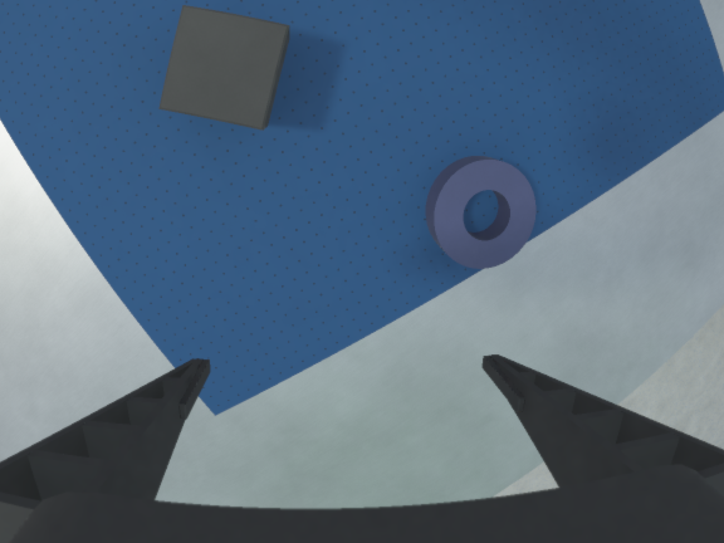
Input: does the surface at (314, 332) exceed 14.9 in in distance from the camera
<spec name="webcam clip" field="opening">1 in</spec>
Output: Nope.
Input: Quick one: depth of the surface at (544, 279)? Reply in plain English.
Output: Close to 13 in.
